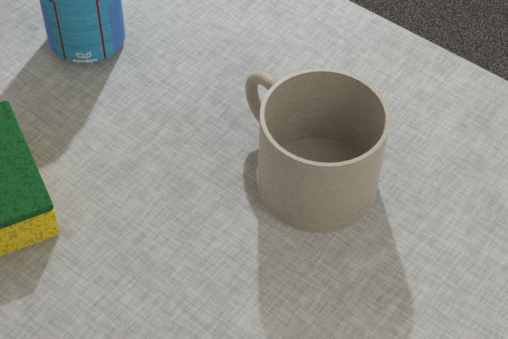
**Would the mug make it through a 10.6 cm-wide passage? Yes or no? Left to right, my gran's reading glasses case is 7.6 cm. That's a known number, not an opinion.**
Yes

